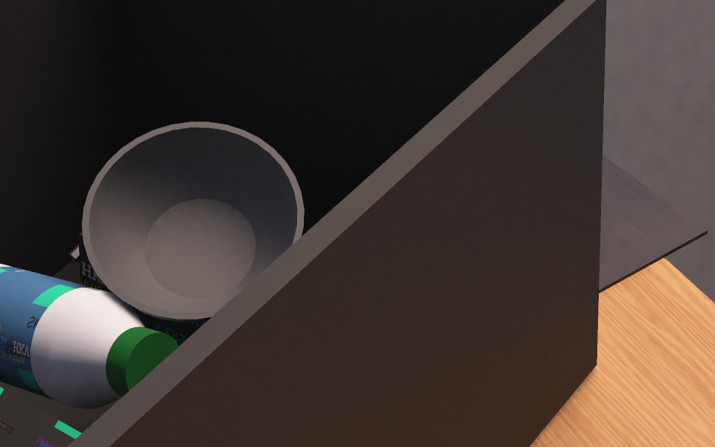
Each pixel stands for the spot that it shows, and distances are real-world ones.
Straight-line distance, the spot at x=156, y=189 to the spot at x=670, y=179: 79.7 centimetres.
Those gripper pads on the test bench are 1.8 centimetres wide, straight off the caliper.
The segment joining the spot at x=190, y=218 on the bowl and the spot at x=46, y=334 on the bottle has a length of 9.4 centimetres.
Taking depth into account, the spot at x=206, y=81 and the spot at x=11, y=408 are 24.2 centimetres apart.
